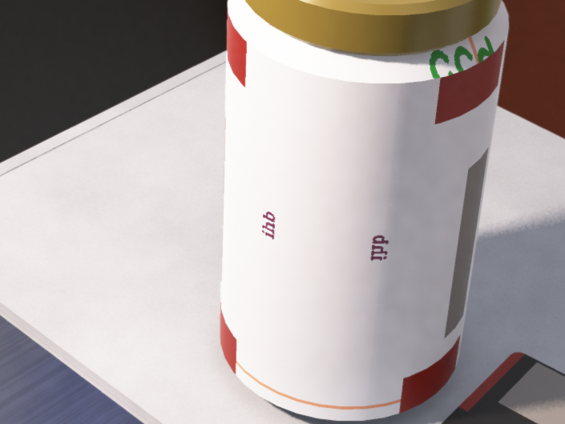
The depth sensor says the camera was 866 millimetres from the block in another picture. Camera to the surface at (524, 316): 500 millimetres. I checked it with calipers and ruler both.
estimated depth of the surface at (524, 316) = 500 millimetres
